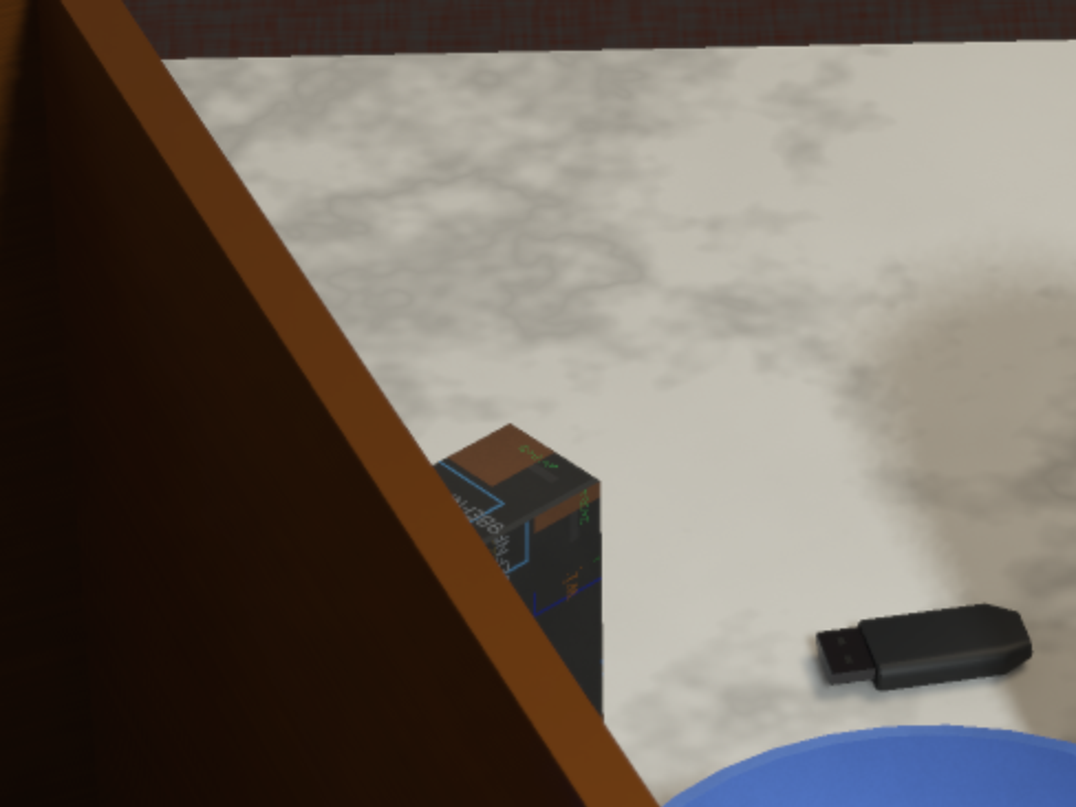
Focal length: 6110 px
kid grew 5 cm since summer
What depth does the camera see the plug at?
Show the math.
Actual size ~ 4.2 cm
Opposite edges: (821, 662), (1026, 634)
Size in the image = sqrt((1026 - 821)**2 + (662 - 634)**2) = 207 px
Depth = focal length * actual size / size in the image = 6110 * 4.2 / 207 = 124.0 cm
